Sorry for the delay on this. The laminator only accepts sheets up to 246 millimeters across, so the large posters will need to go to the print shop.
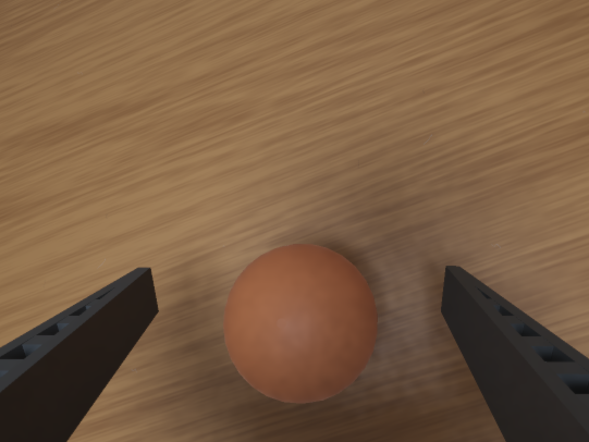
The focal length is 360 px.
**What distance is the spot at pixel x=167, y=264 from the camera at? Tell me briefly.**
Somewhere near 184 millimeters.

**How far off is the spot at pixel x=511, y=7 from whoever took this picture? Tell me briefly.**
Roughly 173 millimeters.

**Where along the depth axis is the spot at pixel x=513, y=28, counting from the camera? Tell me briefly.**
170 millimeters or so.

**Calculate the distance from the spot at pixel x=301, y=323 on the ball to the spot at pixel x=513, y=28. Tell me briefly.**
Somewhere around 173 millimeters.

